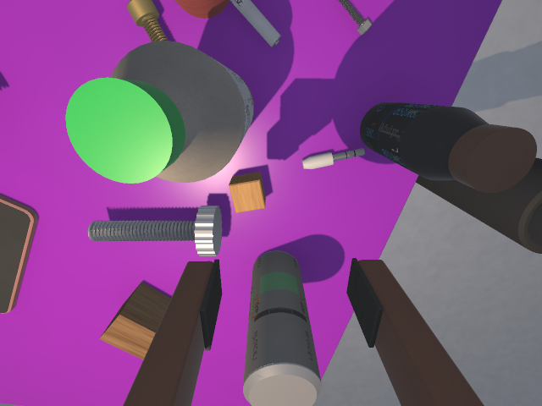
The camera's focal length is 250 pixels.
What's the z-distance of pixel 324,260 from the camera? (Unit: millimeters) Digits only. 287
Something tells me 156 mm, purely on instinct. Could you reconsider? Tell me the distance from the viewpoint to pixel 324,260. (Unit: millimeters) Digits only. 287
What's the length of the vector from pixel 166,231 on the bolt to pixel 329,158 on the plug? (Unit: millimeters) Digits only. 163
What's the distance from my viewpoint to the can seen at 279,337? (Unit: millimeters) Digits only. 178
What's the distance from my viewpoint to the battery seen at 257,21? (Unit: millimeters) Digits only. 189
